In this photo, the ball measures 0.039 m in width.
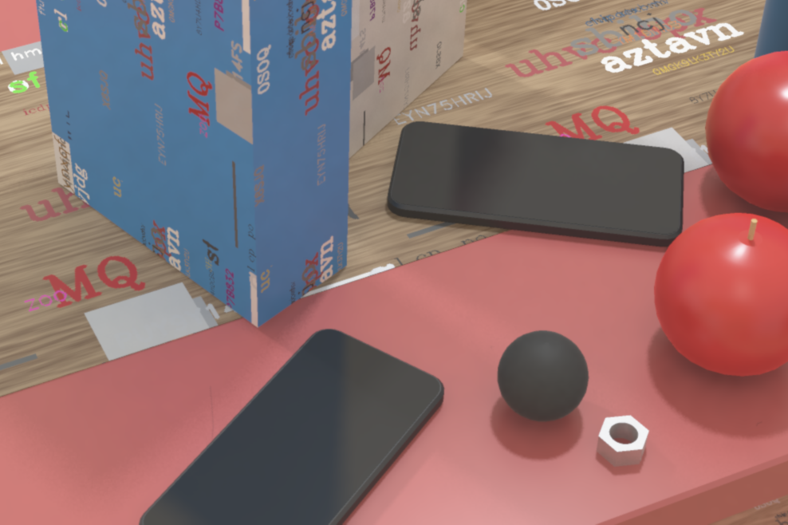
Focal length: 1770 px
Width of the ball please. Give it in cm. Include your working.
Actual size = 3.9 cm (from the question)
So the width is 3.9 cm.
